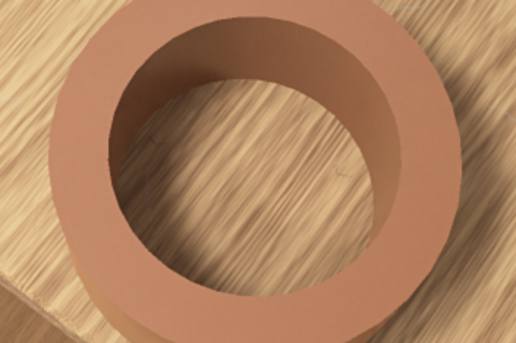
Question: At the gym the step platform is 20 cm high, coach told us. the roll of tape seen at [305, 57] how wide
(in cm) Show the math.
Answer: Depth ~ 33.9 cm
Endpoints: (104, 314), (396, 21)
Size in the image = sqrt((396 - 104)**2 + (314 - 21)**2) = 414 px
Focal length ~ 1270 px
Real size = depth * size in the image / focal length = 33.9 * 414 / 1270 = 11.1 cm
